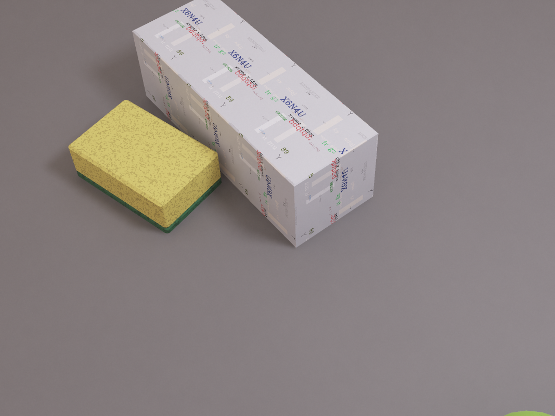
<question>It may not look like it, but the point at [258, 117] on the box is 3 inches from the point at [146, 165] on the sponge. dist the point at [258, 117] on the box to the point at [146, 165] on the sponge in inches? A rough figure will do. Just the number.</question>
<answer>3</answer>
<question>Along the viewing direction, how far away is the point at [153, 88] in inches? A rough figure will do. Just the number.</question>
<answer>22</answer>
